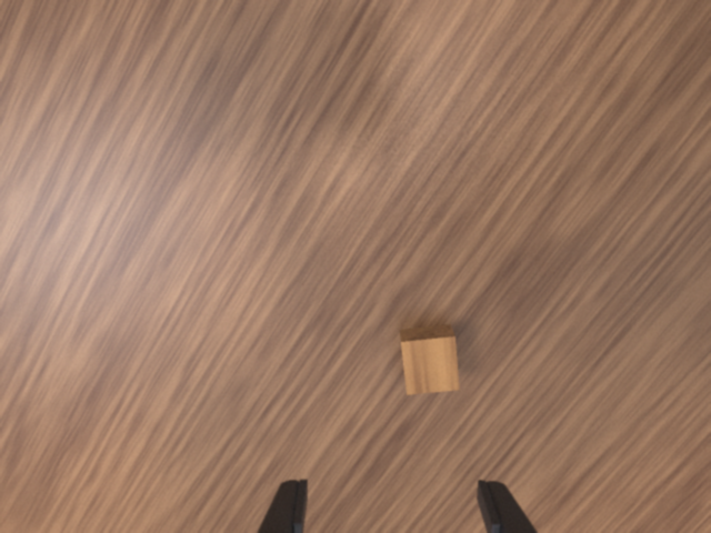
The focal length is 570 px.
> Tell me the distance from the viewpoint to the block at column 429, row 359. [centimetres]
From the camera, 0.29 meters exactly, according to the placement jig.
29 cm.
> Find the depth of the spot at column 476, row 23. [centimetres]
26.2 cm.
